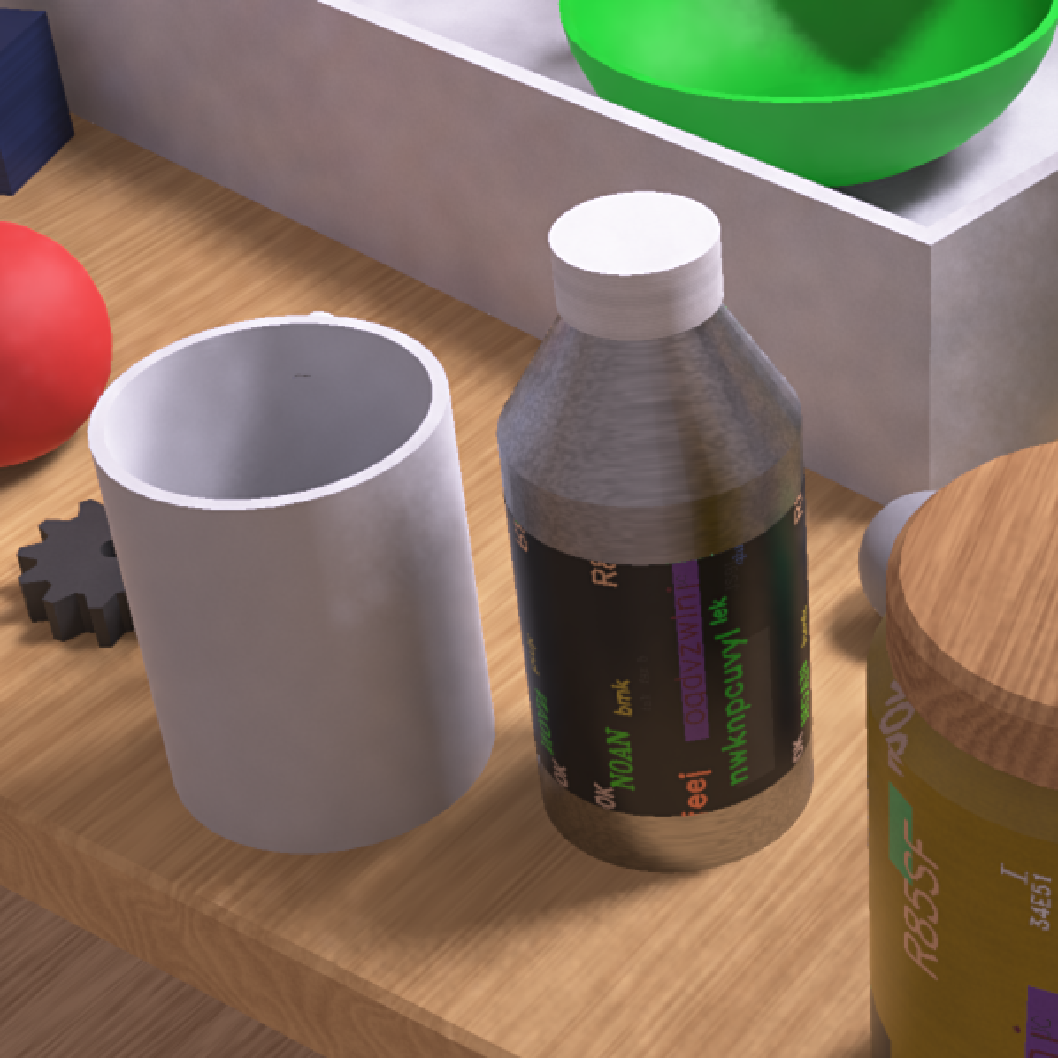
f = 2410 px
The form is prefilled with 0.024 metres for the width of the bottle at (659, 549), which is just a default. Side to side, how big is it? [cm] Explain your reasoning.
Depth ≈ 44.7 cm
Opposite edges: (510, 538), (805, 526)
Apparent size = sqrt((805 - 510)^2 + (538 - 526)^2) = 295 px
Physical size = depth * apparent size / focal length = 44.7 * 295 / 2410 = 5.5 cm
